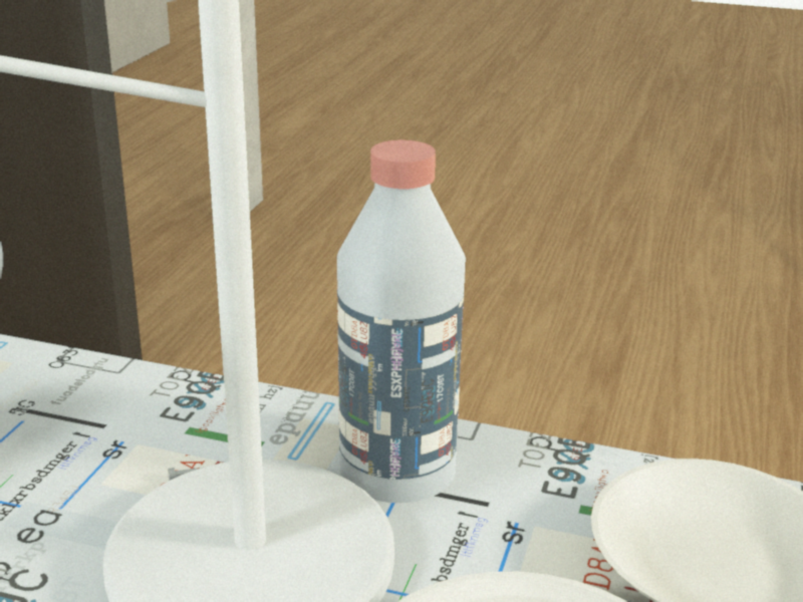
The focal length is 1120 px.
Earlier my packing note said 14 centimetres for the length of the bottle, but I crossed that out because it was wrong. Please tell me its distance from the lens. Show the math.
Physical size: about 18.5 cm
Opposite edges: (400, 140), (400, 502)
Size in the image = 502 - 140 = 362 px
Distance = focal length * physical size / size in the image = 1120 * 18.5 / 362 = 57.2 cm
